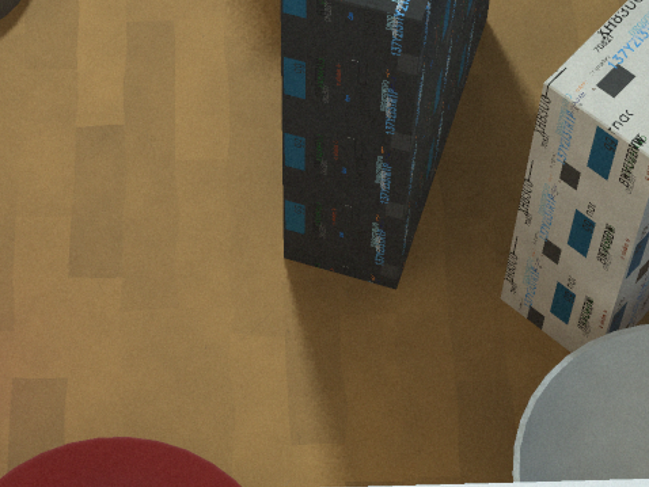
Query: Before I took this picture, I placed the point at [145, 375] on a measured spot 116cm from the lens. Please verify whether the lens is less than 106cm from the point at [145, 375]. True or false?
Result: False
